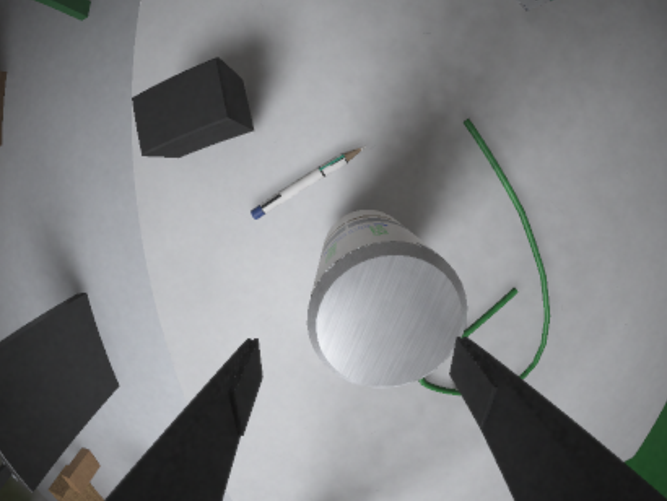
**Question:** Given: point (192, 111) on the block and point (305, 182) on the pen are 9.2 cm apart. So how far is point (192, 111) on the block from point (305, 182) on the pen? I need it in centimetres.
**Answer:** 9.2

